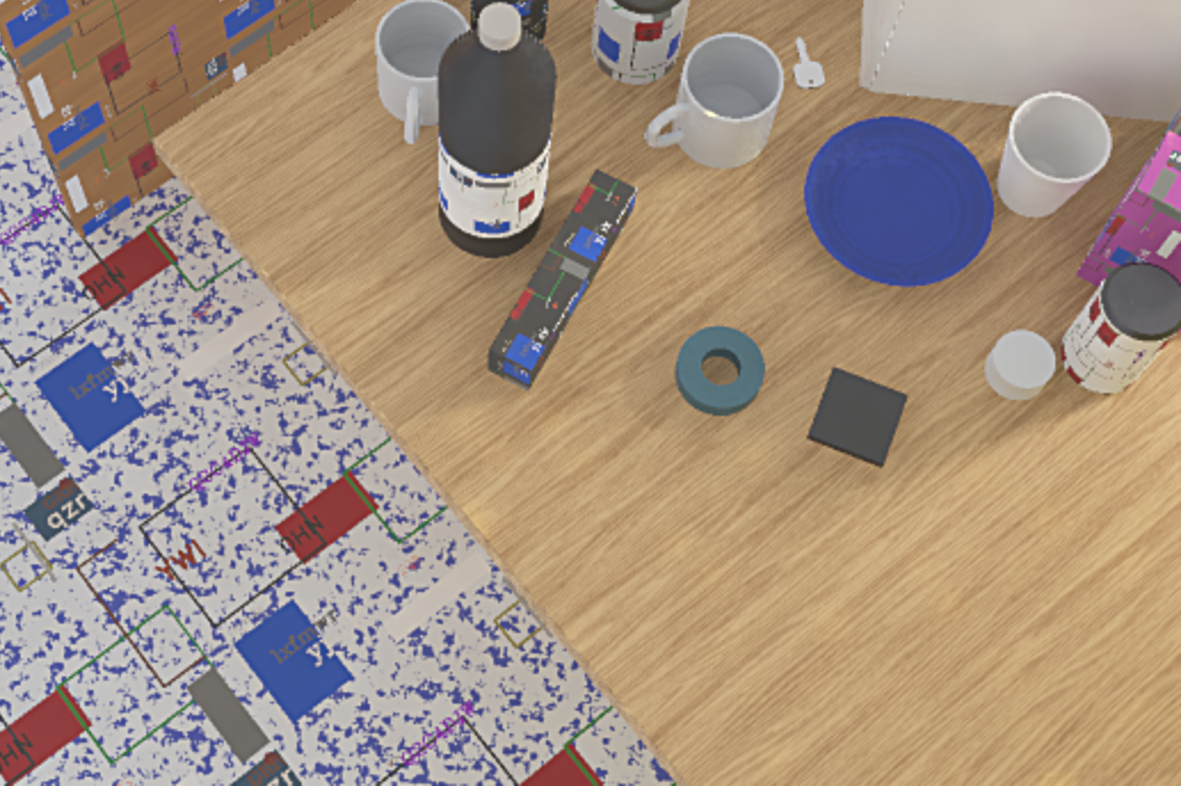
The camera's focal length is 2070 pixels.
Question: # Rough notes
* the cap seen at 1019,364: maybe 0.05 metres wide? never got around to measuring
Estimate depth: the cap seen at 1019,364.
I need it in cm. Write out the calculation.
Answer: True size ~ 5.5 cm
Edges: (995, 390), (1043, 341)
Apparent size = sqrt((1043 - 995)**2 + (390 - 341)**2) = 69 px
Distance = focal length * true size / apparent size = 2070 * 5.5 / 69 = 165.0 cm
